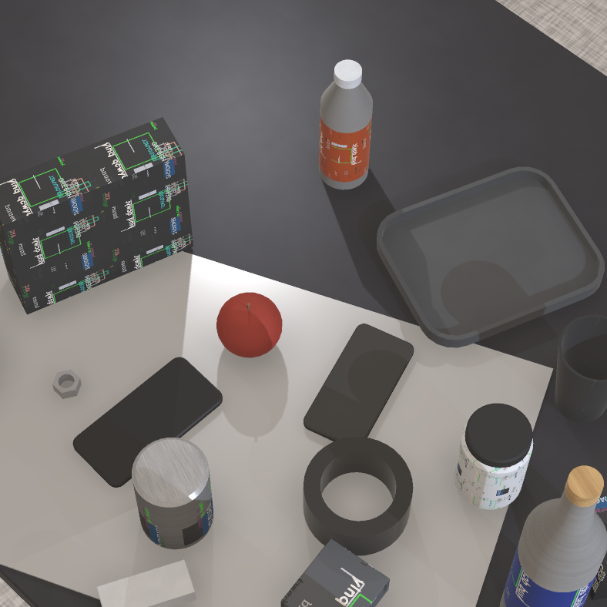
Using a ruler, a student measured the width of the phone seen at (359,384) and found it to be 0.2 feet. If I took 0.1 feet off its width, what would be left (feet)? 0.1 feet
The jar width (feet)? about 0.2 feet
